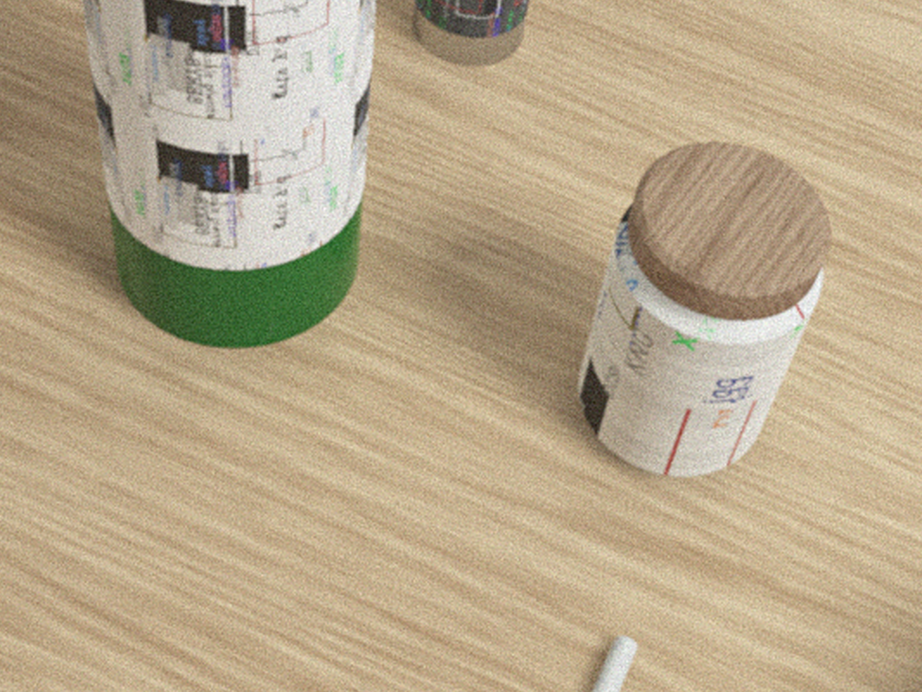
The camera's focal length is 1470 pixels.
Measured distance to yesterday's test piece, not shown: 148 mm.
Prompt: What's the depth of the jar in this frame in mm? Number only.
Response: 395

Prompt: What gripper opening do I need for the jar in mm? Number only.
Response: 57

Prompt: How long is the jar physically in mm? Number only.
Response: 105

